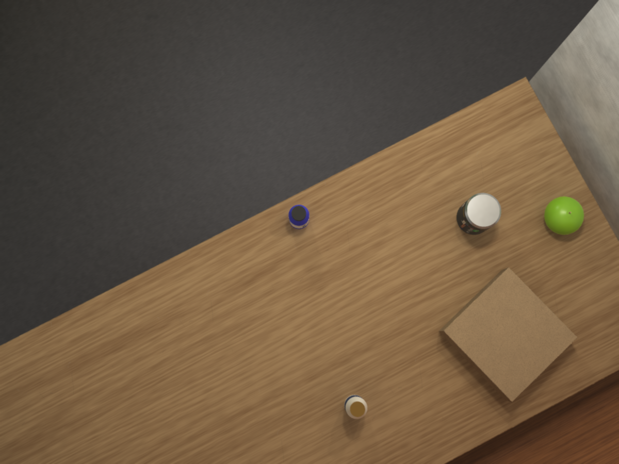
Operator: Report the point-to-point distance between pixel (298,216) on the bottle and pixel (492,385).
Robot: 0.53 m
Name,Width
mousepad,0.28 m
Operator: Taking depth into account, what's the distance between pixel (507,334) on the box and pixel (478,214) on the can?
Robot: 0.25 m
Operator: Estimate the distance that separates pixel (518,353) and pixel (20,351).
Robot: 1.03 m
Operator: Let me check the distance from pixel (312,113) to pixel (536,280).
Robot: 1.09 m
